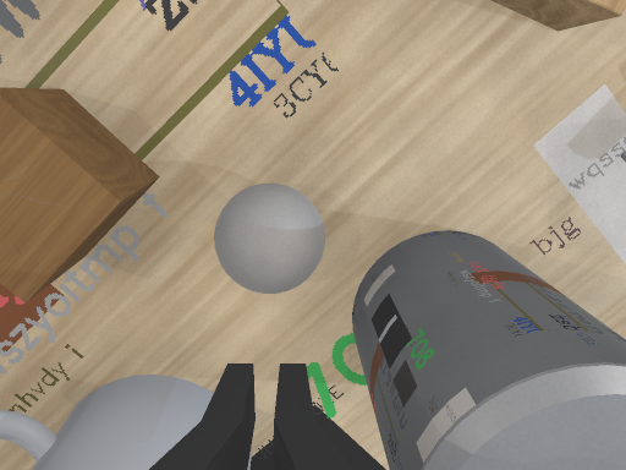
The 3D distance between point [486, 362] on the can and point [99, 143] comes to 139 mm.
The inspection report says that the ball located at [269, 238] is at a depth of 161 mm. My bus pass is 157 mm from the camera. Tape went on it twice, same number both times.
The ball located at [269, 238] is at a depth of 161 mm.
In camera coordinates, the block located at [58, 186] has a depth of 147 mm.
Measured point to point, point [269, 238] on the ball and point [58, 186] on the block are 66 mm apart.
